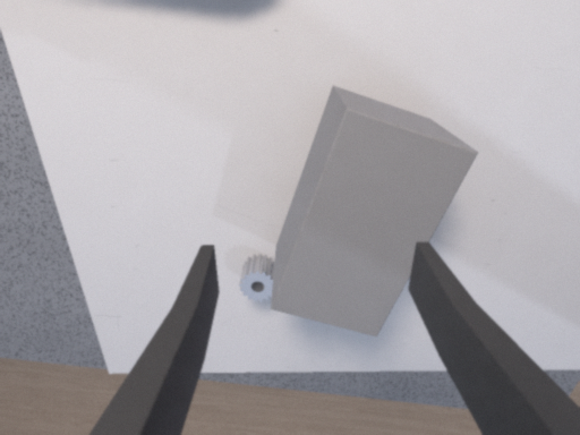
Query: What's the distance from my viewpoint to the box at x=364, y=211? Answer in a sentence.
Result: In camera coordinates, the box at x=364, y=211 has a depth of 19.2 centimeters.
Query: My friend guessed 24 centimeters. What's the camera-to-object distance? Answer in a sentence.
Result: The box at x=364, y=211 sits 19.2 centimeters from the camera.
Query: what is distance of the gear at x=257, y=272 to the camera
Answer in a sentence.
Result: The gear at x=257, y=272 has a depth from the camera of 26.8 centimeters.
